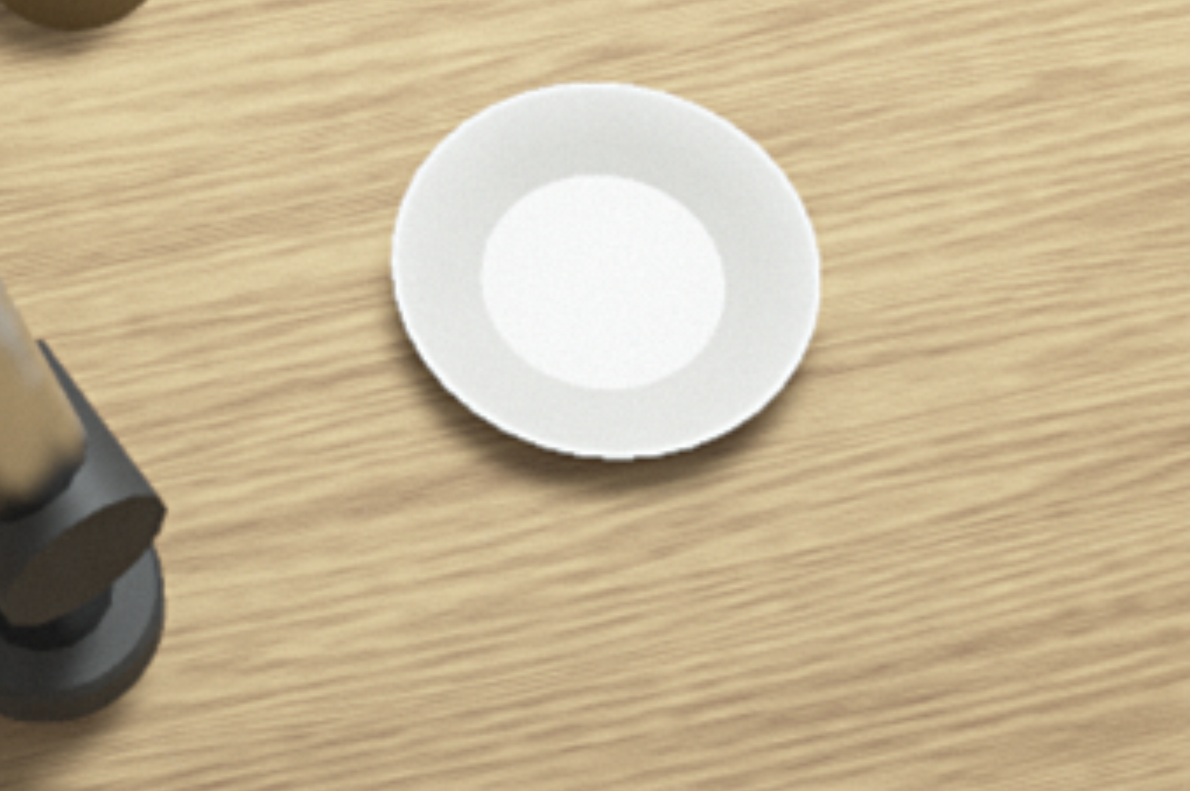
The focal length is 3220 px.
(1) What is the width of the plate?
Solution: 0.7 ft.
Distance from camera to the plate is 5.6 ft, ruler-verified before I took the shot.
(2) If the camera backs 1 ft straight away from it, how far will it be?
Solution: 6.6 ft.
